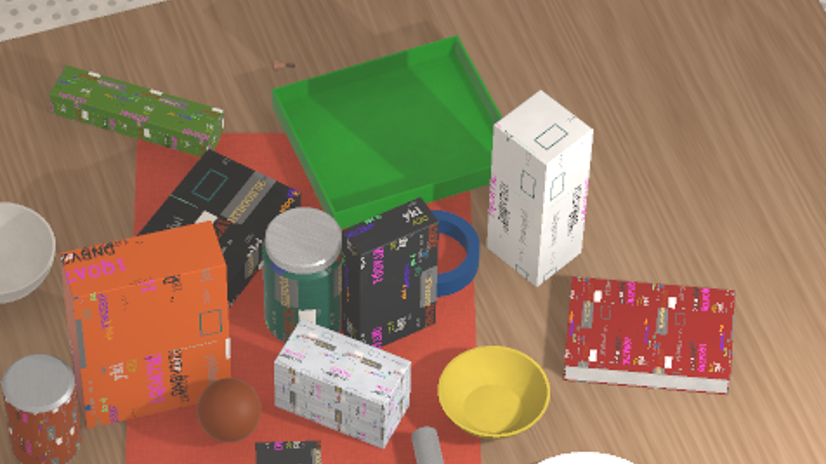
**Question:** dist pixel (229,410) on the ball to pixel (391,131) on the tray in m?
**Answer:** 0.46 meters

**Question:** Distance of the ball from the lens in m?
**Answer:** 3.33 meters

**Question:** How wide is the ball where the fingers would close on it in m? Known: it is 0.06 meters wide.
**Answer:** 0.06 meters

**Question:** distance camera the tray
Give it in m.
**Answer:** 3.47 meters

